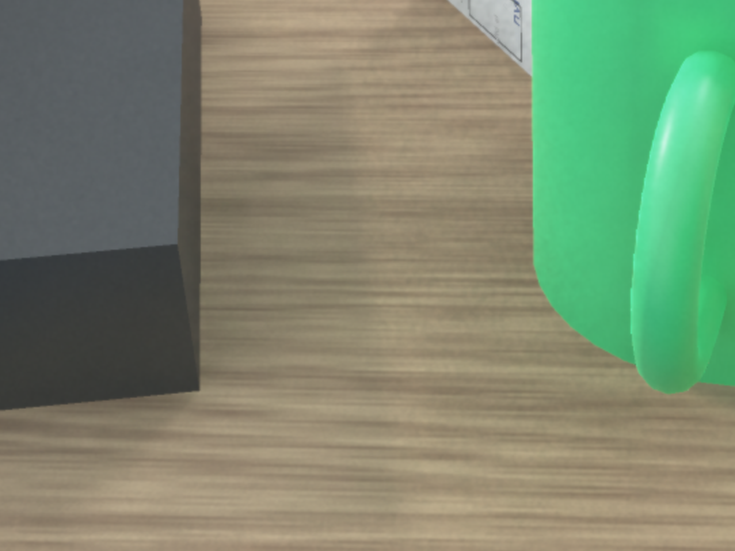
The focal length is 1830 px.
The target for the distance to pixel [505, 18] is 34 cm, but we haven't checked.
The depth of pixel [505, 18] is 39.9 cm.
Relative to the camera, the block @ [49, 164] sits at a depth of 32.4 cm.
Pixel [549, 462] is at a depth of 30.5 cm.
